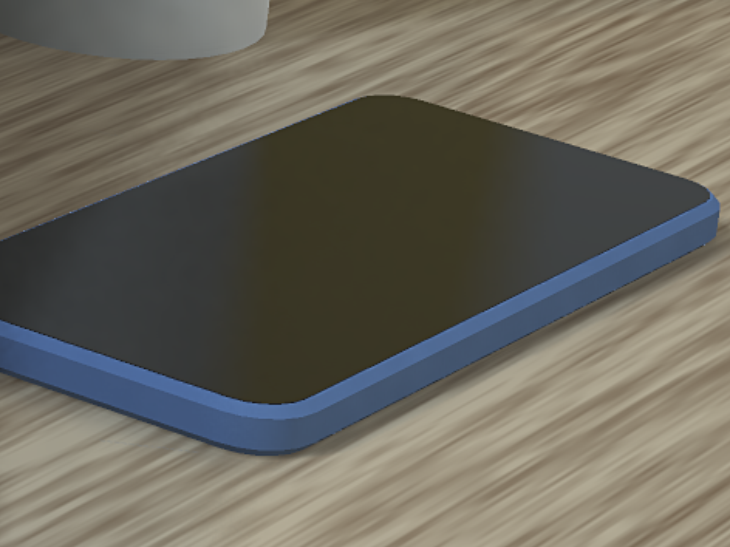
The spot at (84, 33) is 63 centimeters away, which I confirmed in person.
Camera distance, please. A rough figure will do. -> 63 centimeters.
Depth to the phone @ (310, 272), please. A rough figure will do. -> 54 centimeters.
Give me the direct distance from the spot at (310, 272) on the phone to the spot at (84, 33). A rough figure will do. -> 10 centimeters.
